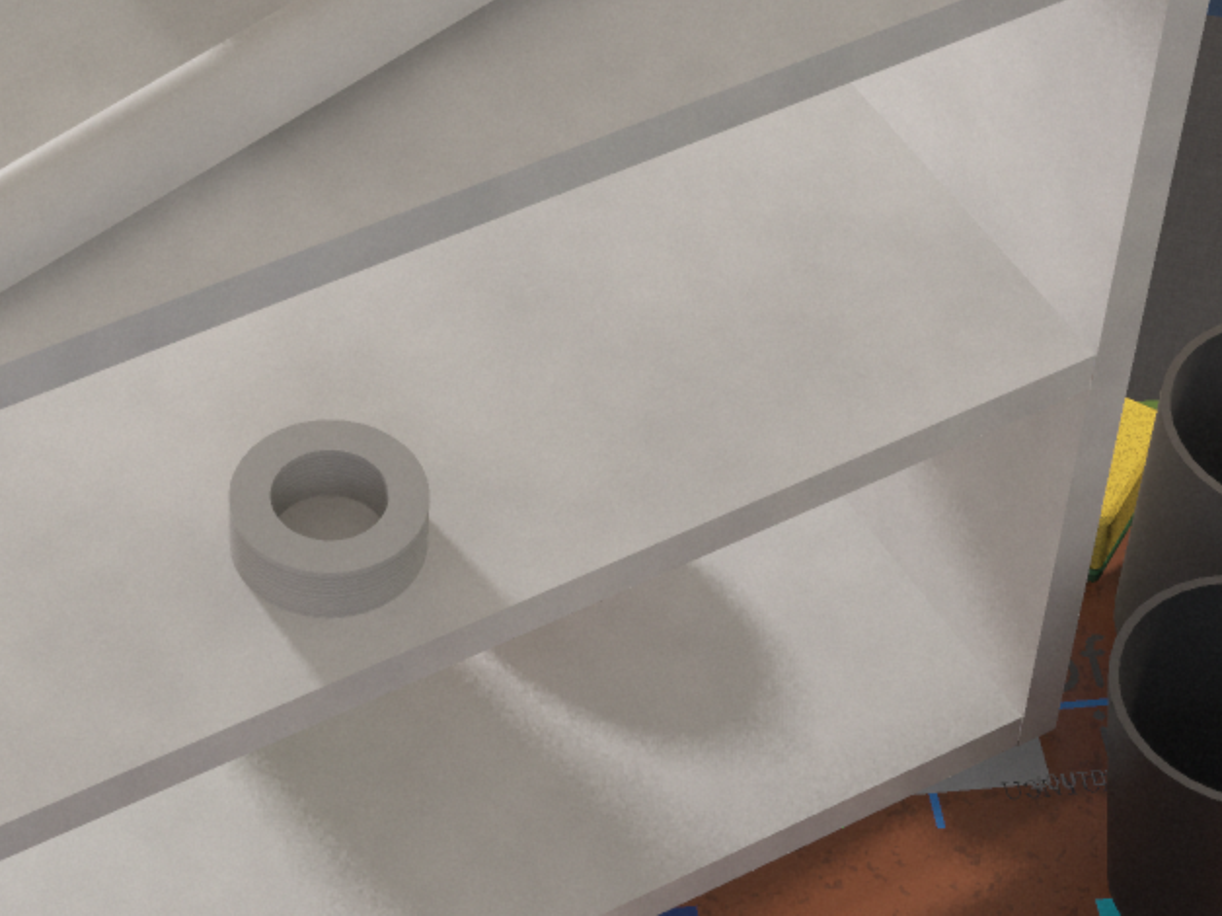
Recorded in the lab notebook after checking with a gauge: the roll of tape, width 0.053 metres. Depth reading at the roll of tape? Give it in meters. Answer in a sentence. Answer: It's 1.087 metres away.
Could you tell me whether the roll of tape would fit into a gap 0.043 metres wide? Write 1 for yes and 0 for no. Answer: 0
